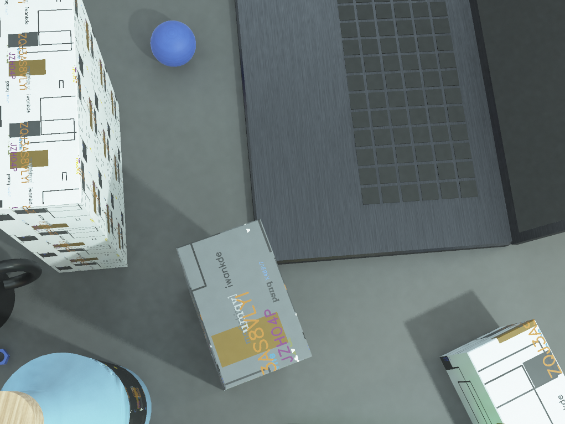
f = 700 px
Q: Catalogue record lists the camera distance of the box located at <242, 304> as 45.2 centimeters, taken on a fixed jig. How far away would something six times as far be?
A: Going by the figure you gave, it's 271.2 centimeters.
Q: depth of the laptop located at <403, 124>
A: 67.3 centimeters.
